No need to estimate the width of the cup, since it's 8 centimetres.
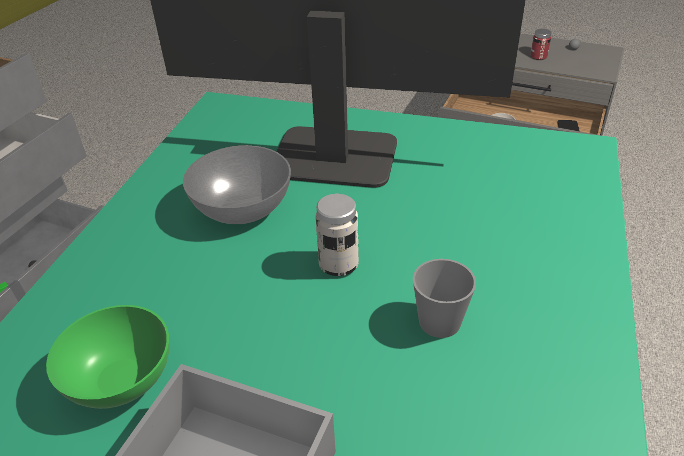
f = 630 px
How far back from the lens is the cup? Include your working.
Real size ≈ 8.0 cm (your figure)
Edge pixels: (413, 286), (467, 307)
Size in pixels = √((467 − 413)² + (307 − 286)²) = 58 px
Depth = focal length × real size ÷ size in pixels = 630 × 8.0 ÷ 58 = 86.9 cm
